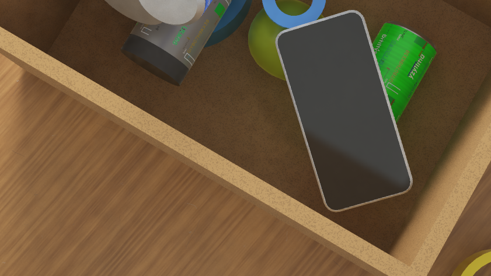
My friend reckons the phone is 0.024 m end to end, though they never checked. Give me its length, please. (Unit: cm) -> 15.6cm.
